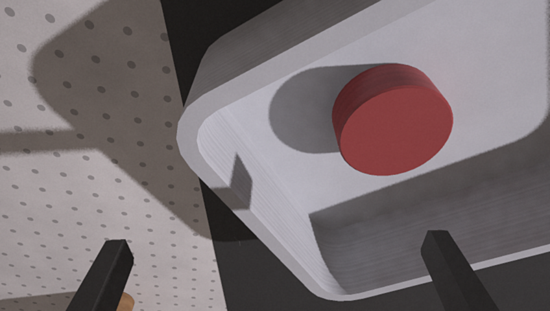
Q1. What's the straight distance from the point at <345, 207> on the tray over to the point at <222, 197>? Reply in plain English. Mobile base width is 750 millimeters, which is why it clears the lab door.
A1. As the crow flies, the point at <345, 207> on the tray to the point at <222, 197> is 102 millimeters.

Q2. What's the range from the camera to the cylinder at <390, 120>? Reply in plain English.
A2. Measured from the camera, the cylinder at <390, 120> is 141 millimeters away.

